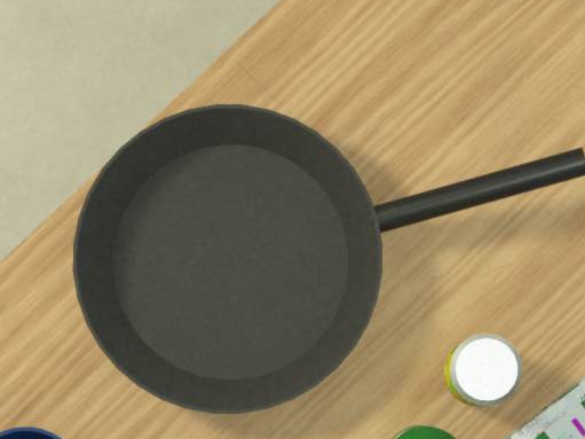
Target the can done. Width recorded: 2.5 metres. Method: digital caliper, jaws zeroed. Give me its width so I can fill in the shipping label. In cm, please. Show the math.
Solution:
2.5 metres can't be right, so I'll go by the picture.
Depth ≈ 167.0 cm
Endpoints: (444, 369), (521, 369)
Size in the image = 521 − 444 = 77 px
Focal length ≈ 2270 px
True size = depth × size in the image / focal length = 167.0 × 77 / 2270 = 5.7 cm
